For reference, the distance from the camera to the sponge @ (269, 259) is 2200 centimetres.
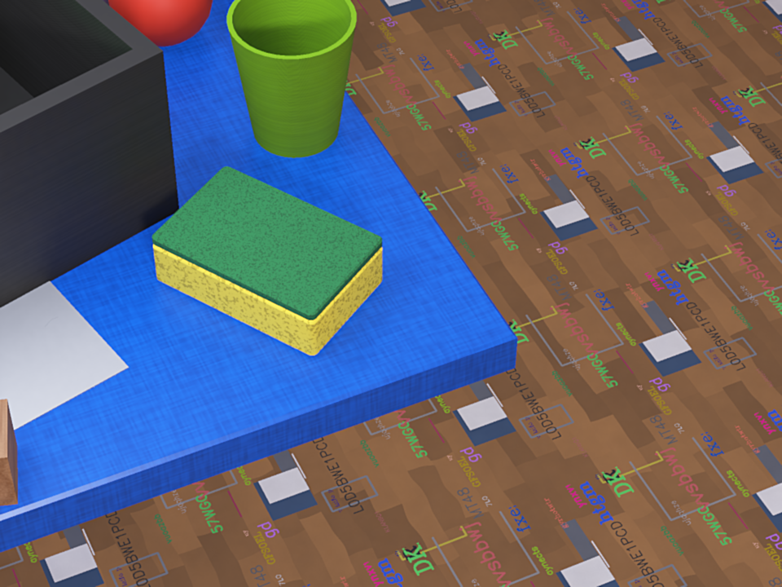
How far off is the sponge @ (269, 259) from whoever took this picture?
Roughly 102.7 centimetres. The 2200 centimetres figure must have the wrong number or unit.
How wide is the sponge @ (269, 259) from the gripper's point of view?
7.7 centimetres
